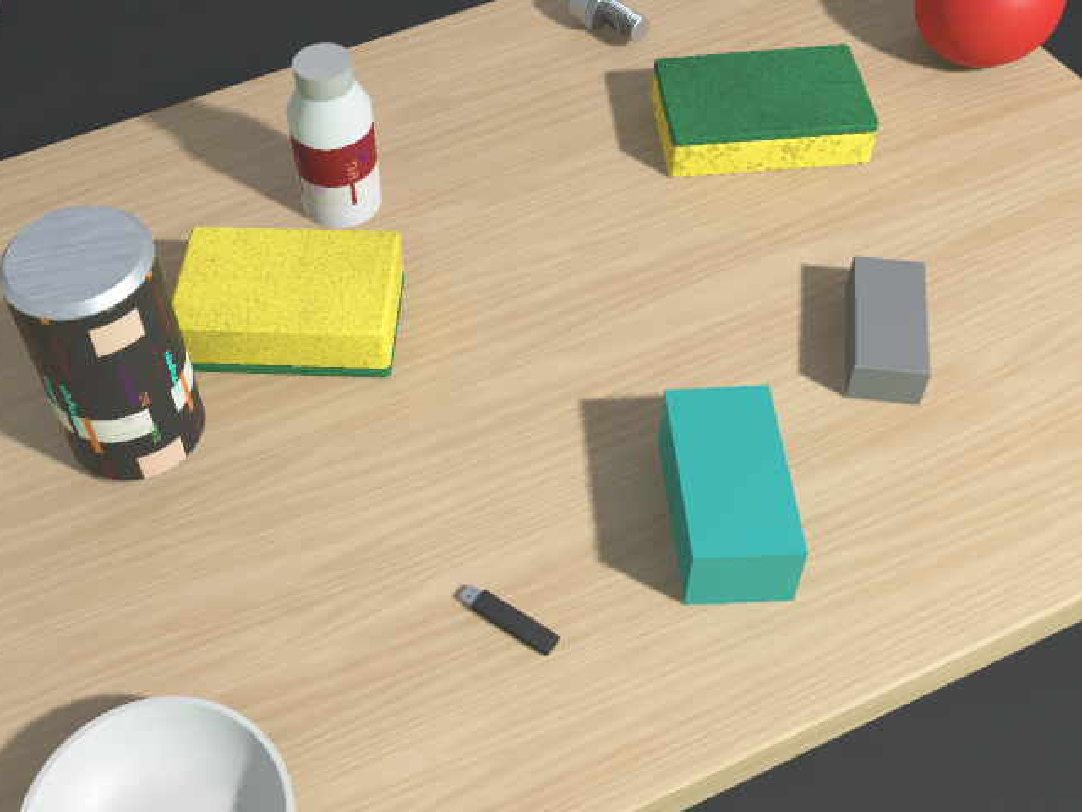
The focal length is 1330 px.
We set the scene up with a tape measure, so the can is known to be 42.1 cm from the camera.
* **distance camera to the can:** 42.1 cm
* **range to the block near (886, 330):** 47.9 cm
